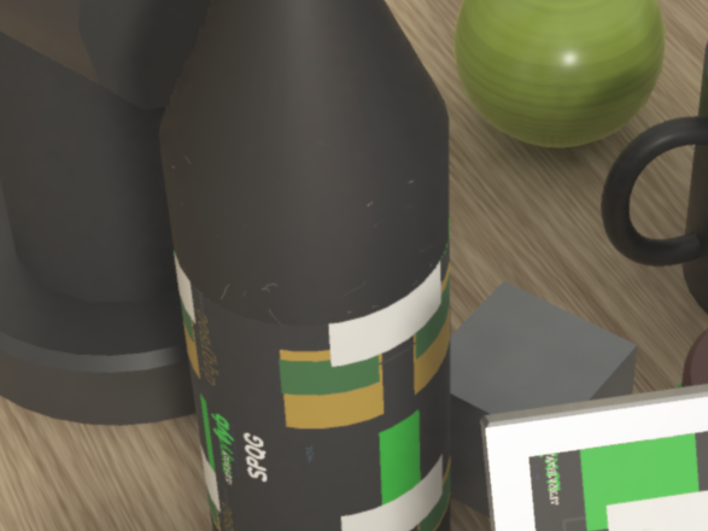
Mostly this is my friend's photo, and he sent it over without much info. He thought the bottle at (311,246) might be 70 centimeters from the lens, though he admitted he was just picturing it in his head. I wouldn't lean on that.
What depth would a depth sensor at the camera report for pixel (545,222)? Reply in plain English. It's roughly 77.2 centimeters from the lens.
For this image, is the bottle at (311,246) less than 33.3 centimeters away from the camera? Nope
